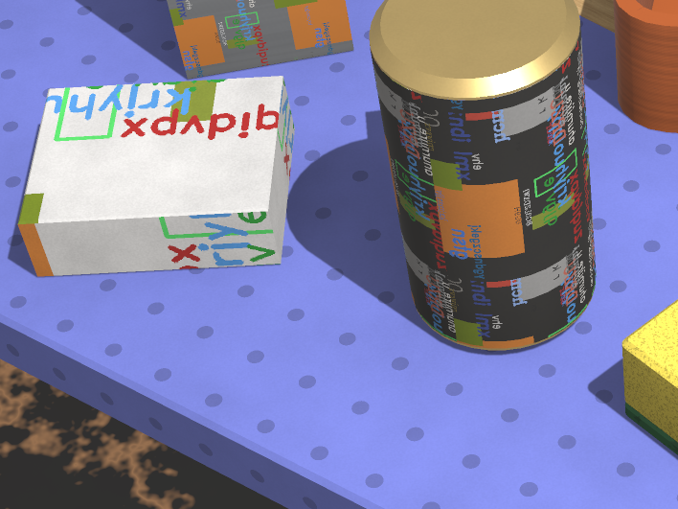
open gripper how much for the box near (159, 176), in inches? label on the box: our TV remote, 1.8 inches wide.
It measures about 3.8 inches.
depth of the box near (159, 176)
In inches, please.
The depth is 27.7 inches.
